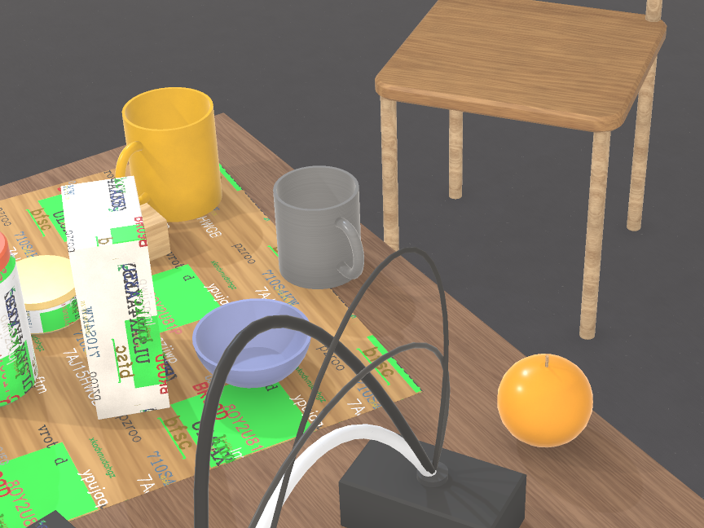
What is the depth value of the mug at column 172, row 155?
140.1 centimeters
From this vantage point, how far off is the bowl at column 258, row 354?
125.6 centimeters
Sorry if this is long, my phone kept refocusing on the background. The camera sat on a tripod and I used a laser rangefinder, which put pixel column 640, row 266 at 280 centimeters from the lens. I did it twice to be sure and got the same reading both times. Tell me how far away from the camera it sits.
280 centimeters
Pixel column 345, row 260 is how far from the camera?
132.9 centimeters
